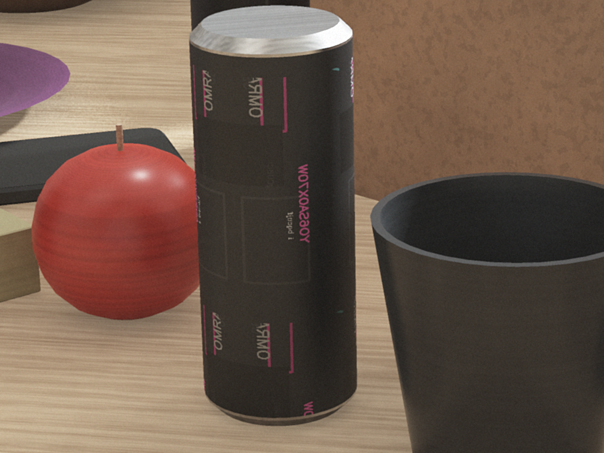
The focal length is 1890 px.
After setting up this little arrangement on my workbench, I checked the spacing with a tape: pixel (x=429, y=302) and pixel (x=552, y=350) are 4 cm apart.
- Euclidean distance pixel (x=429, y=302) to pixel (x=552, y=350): 4 cm
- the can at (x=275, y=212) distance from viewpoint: 63 cm
